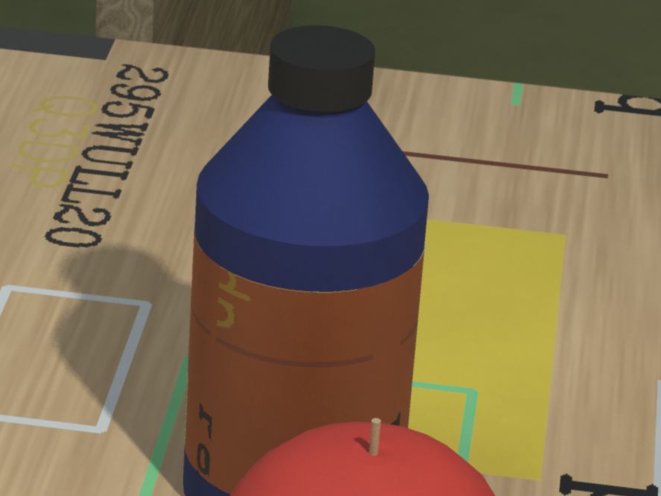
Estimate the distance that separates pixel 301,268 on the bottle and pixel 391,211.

3.1 centimetres.

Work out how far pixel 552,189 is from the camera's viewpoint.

106.2 centimetres.

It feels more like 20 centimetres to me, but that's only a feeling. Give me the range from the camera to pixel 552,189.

106.2 centimetres.

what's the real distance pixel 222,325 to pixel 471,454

11.8 centimetres.

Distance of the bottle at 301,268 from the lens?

79.8 centimetres.

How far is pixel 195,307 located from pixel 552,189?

26.4 centimetres.

